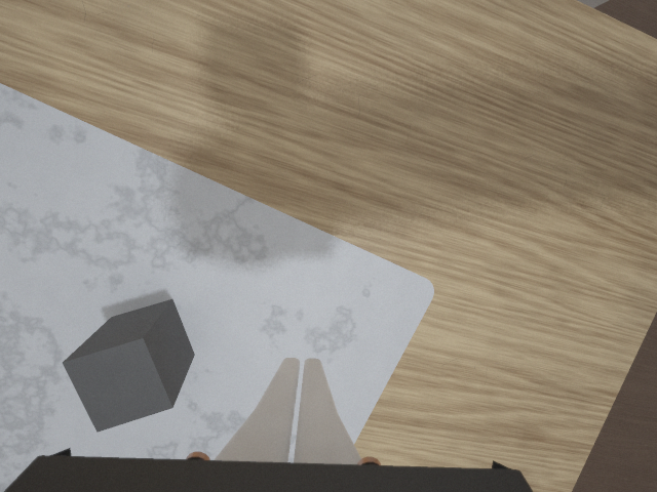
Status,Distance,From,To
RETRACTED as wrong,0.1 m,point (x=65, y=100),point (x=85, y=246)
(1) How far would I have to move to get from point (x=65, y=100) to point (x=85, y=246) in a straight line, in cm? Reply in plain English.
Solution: The Euclidean distance from point (x=65, y=100) to point (x=85, y=246) measures 9.7 cm.
